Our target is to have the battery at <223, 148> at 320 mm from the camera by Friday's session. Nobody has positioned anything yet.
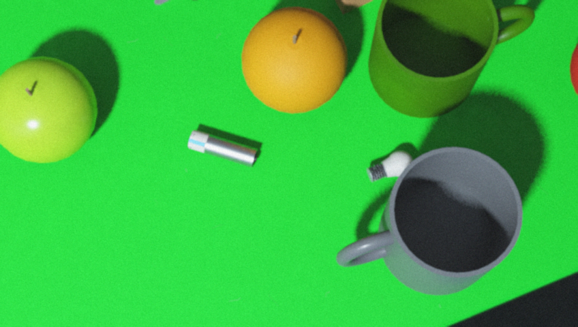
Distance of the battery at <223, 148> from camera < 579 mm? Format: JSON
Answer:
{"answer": false}
